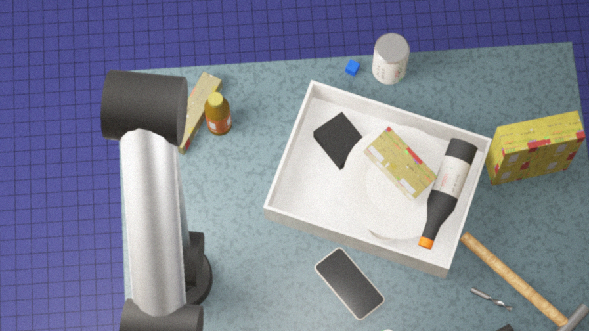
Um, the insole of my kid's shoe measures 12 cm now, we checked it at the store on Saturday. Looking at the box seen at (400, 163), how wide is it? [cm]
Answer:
My estimate is 7 cm.
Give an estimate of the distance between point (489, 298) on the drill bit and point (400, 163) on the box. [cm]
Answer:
About 34 cm apart.
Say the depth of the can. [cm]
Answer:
Close to 263 cm.
